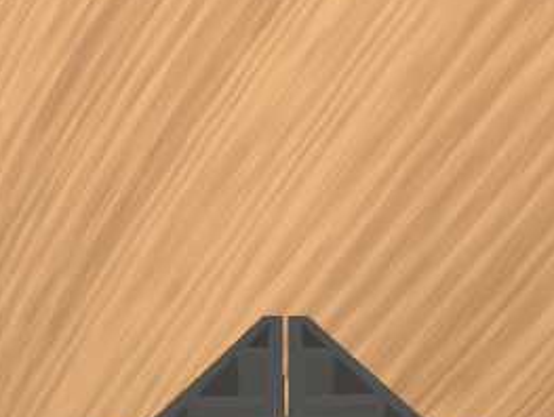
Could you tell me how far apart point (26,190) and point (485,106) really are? Just about 12 centimeters.
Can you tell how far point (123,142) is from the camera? Looks like 14.2 centimeters.
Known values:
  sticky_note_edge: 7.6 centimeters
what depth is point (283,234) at 14.9 centimeters, roughly.
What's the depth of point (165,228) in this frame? Looks like 14.8 centimeters.
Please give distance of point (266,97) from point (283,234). About 3.5 centimeters apart.
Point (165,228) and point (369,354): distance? I get 6.6 centimeters.
